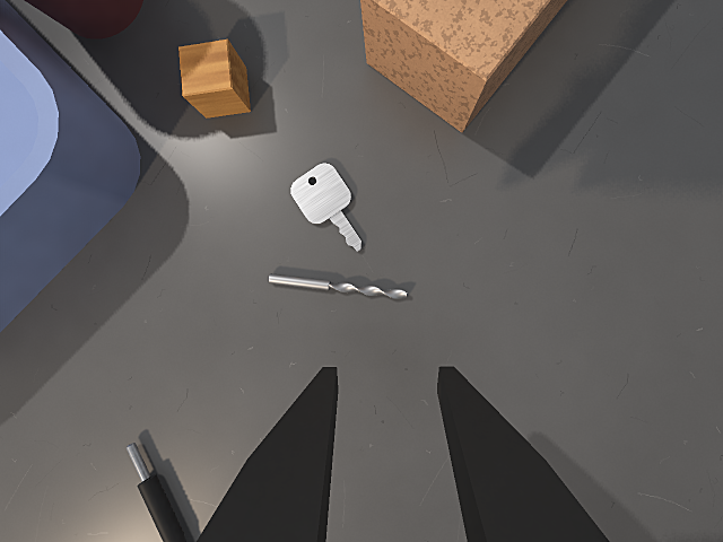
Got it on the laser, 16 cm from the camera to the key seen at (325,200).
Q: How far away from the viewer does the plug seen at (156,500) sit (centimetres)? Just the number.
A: 15.5
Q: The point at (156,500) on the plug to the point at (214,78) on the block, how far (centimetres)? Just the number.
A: 17.2
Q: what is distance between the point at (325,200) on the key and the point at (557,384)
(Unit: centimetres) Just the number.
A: 12.1
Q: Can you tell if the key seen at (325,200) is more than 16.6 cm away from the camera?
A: Nope.
